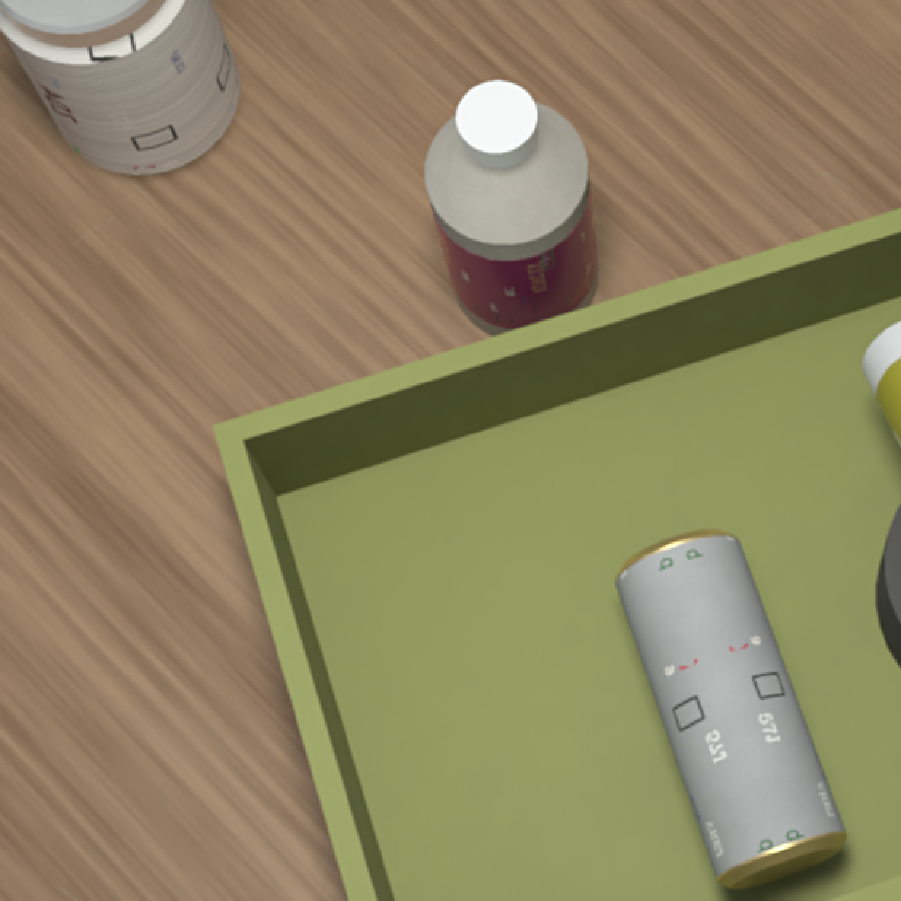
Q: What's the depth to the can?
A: 83.5 cm
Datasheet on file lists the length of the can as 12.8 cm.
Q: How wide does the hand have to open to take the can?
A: 4.8 cm
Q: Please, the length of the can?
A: 12.8 cm
